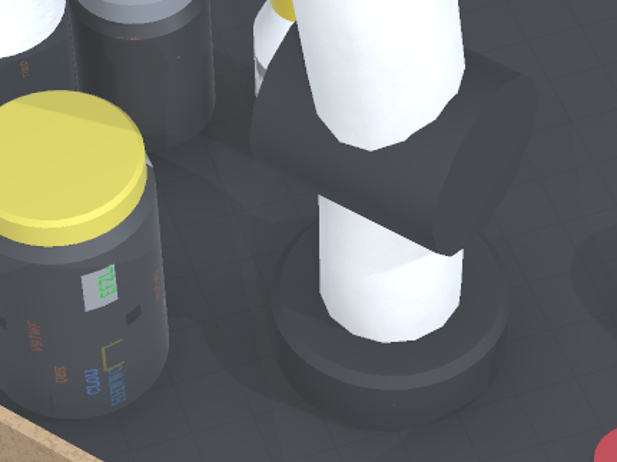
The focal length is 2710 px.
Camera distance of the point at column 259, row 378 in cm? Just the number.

111.8

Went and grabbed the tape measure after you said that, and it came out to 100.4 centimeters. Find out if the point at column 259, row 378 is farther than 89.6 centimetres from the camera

yes

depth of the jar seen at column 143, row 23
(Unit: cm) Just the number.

101.8

